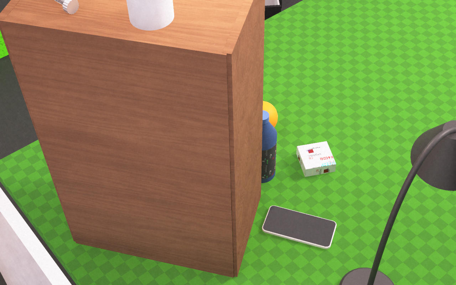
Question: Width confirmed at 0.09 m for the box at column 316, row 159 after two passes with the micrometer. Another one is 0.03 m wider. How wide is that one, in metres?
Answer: That comes to 0.12 m.

